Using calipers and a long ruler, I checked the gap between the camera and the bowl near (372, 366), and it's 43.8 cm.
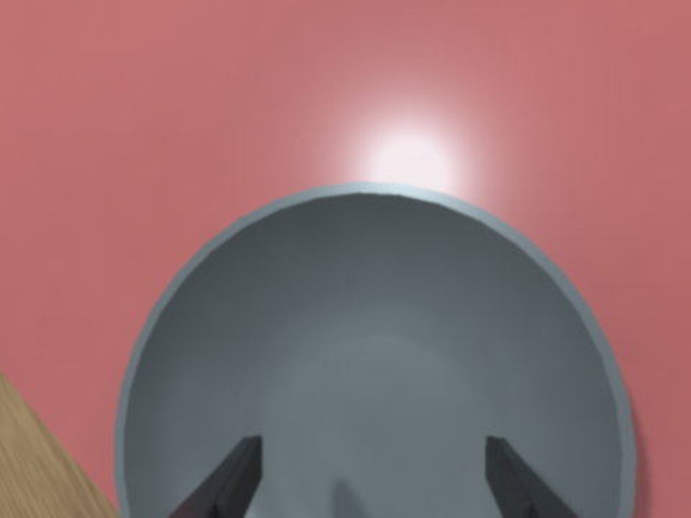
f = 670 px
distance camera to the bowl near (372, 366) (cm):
43.8
